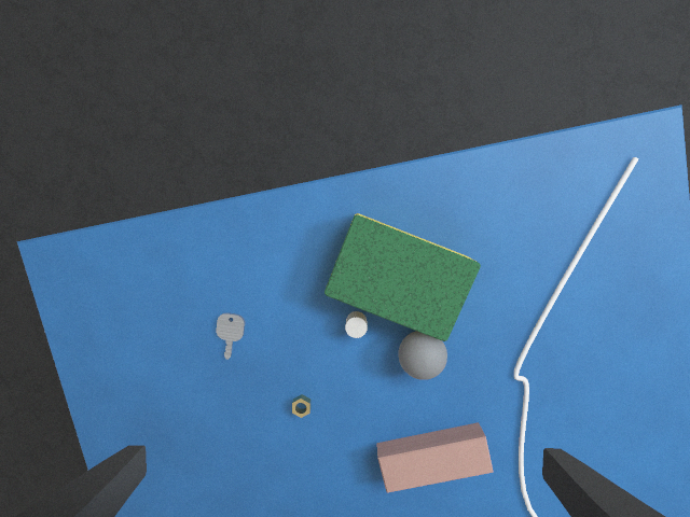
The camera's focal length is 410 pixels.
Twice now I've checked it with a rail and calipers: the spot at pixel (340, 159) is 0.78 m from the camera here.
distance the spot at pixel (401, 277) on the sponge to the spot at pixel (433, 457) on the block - 0.132 m
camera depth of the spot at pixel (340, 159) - 0.78 m
